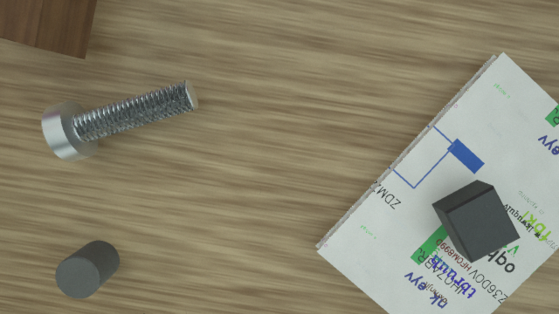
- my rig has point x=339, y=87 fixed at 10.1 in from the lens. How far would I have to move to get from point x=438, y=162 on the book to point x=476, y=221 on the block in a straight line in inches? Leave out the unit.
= 1.7
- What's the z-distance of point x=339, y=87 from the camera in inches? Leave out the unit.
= 10.1
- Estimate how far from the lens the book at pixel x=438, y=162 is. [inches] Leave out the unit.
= 9.8
